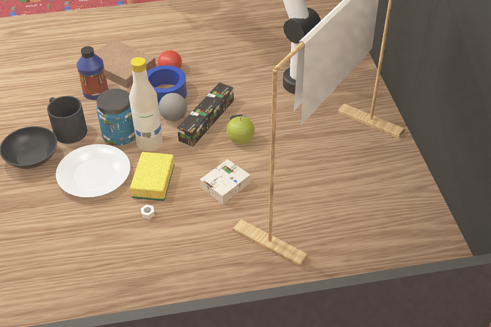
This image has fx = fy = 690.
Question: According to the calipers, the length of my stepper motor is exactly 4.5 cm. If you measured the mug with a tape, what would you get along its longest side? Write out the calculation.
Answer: Depth ≈ 159.6 cm
Edges: (61, 96), (72, 142)
Span in pixels = √((72 - 61)² + (142 - 96)²) = 47 px
Physical span = depth × span in pixels / focal length = 159.6 × 47 / 690 = 10.9 cm
